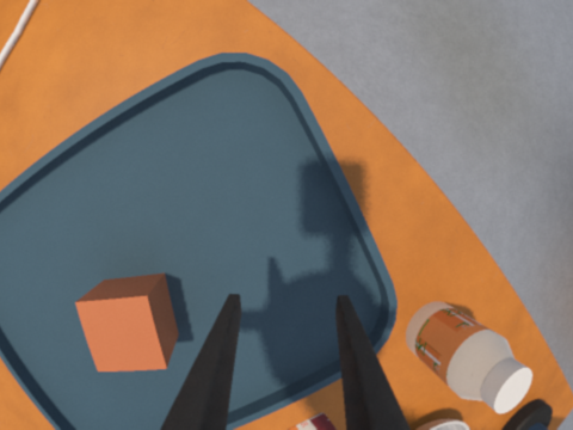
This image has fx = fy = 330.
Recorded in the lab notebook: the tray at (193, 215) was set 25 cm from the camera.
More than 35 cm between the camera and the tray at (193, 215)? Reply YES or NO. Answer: NO
